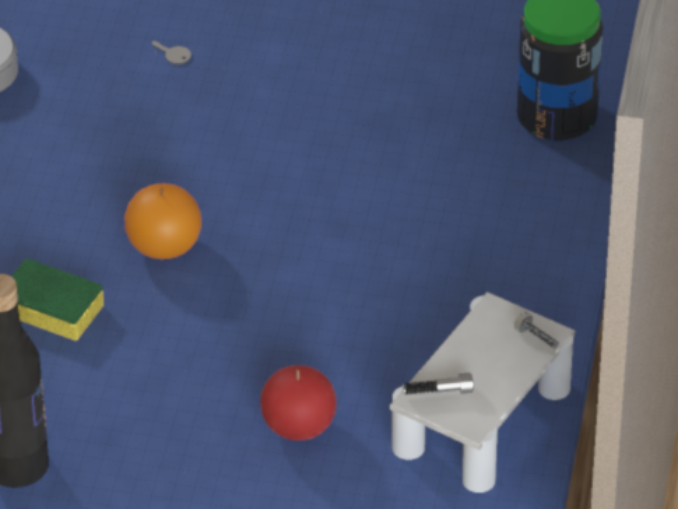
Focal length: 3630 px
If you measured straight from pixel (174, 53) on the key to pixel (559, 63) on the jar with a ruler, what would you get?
0.4 m

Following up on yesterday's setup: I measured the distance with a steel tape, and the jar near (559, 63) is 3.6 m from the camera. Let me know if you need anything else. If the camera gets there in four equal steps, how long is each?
Going by the figure you gave, it's 0.9 m.

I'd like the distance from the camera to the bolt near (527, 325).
It's 3.4 m away.

